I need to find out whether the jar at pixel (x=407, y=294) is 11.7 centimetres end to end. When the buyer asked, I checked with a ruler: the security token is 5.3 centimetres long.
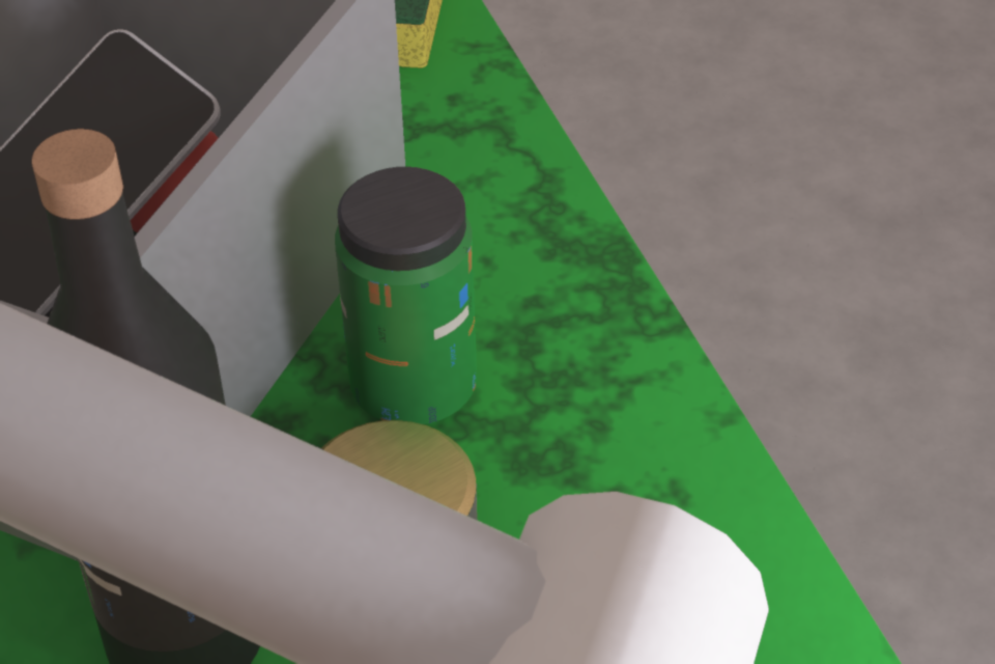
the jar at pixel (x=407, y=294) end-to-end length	13.5 centimetres
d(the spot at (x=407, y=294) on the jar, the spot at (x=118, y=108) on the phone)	16.8 centimetres
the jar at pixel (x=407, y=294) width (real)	6.6 centimetres
